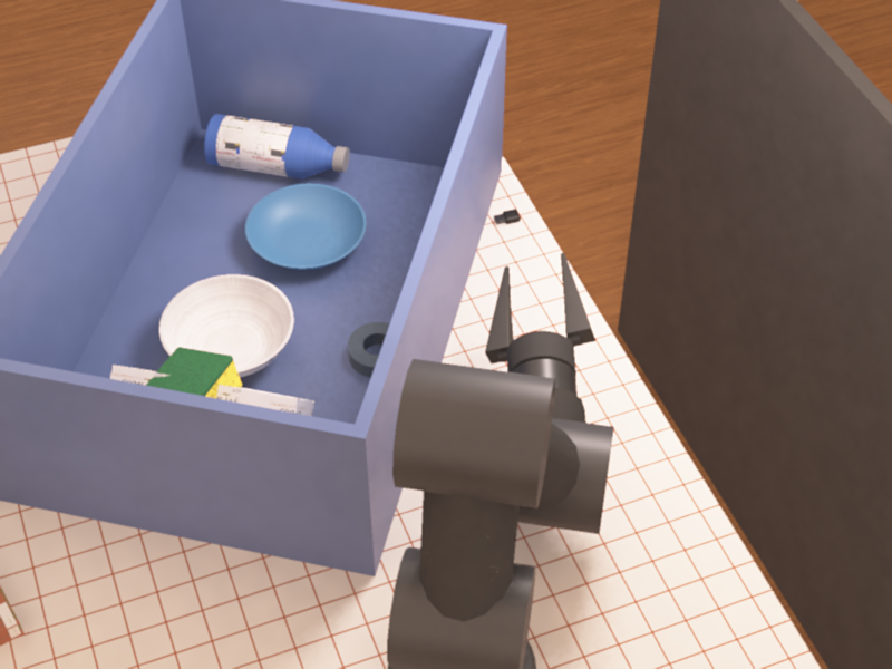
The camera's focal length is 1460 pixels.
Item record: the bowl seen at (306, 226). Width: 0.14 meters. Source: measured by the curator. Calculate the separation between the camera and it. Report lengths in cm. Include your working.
True size ≈ 14.0 cm (as stated)
Opposite edges: (245, 226), (365, 226)
Apparent size = 365 - 245 = 120 px
Depth = focal length * true size / apparent size = 1460 * 14.0 / 120 = 170.3 cm
